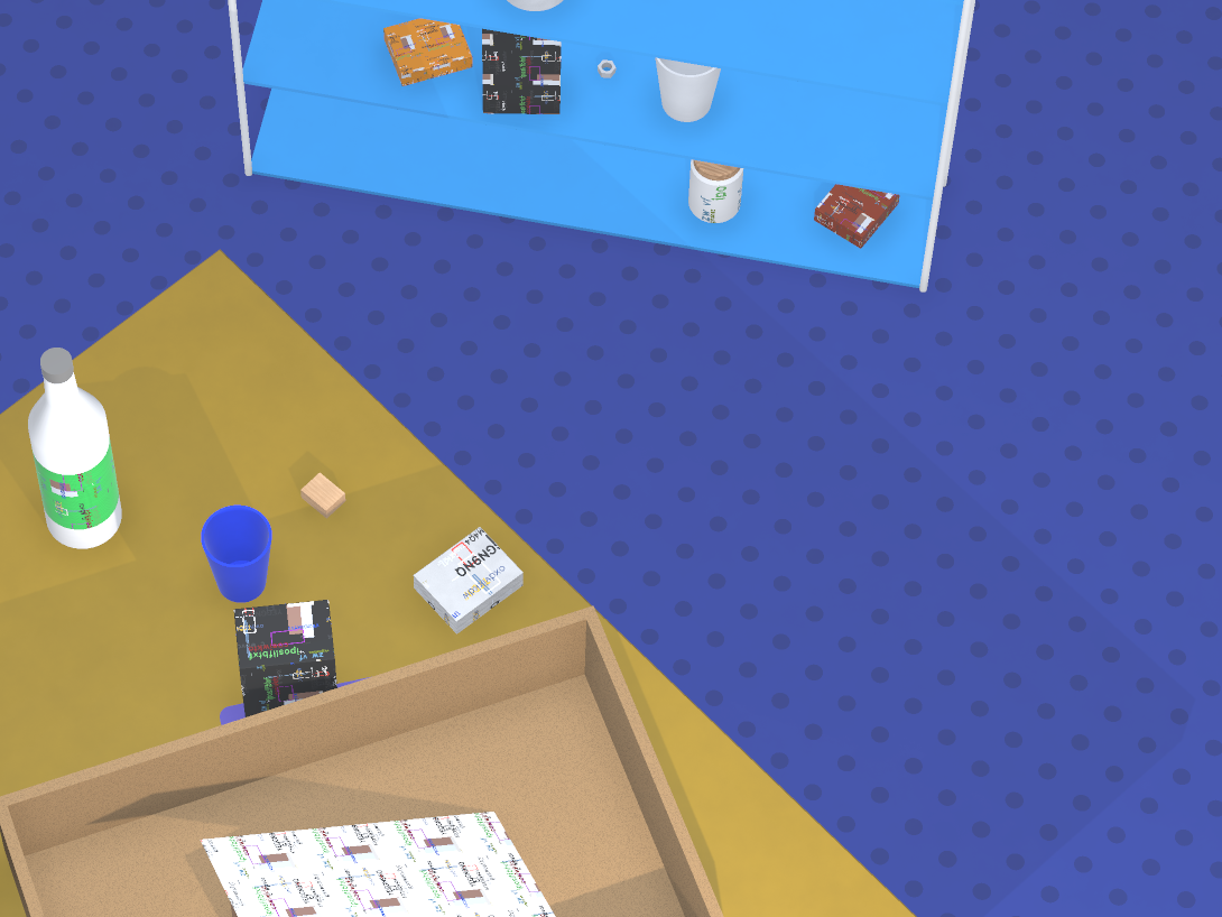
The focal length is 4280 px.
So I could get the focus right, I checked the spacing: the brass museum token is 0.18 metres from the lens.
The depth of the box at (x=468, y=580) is 4.22 metres.
